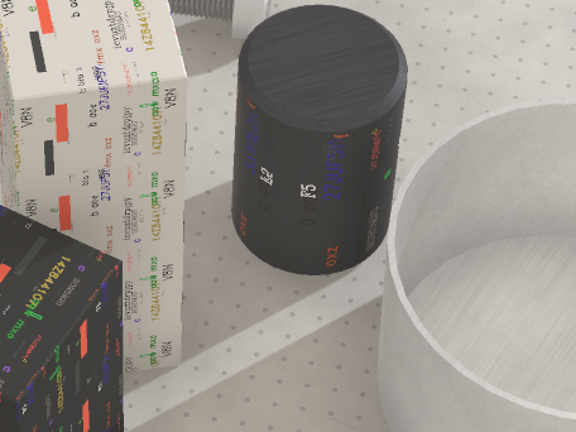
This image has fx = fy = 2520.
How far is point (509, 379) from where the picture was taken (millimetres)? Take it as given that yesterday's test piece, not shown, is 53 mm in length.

about 1124 mm

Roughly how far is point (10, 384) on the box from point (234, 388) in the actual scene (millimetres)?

about 176 mm

